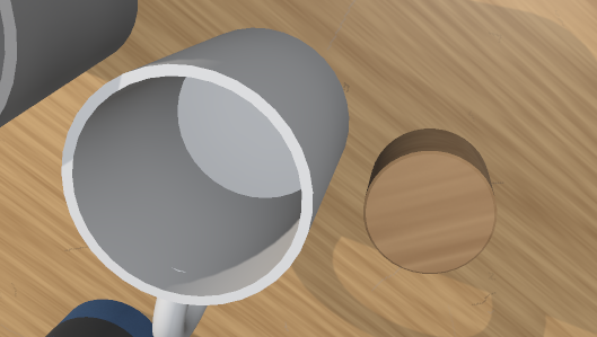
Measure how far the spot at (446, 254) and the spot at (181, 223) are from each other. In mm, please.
92 mm
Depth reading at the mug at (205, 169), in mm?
262 mm
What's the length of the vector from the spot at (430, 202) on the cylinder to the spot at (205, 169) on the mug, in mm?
92 mm
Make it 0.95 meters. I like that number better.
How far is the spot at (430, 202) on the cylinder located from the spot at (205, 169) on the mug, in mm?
92 mm
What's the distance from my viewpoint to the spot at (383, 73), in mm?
241 mm
